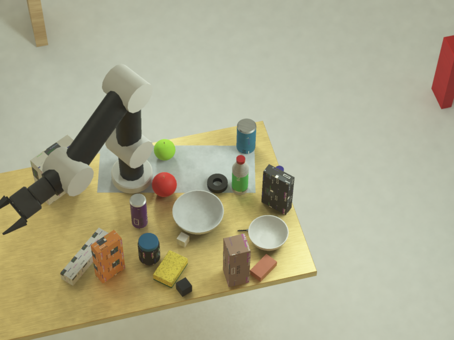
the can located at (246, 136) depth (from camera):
385 cm.
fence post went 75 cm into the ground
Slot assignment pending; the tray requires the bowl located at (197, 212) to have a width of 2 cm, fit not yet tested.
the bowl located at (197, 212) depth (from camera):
379 cm.
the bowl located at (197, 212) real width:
17 cm.
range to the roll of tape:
383 cm.
